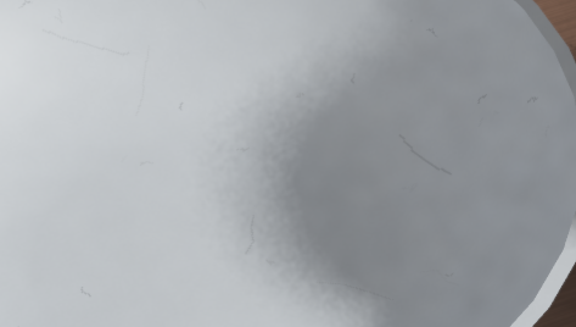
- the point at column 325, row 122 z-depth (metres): 0.455
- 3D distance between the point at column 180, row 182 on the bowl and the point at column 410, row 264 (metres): 0.052
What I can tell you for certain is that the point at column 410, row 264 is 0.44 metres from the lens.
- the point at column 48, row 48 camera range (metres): 0.473
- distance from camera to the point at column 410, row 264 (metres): 0.44
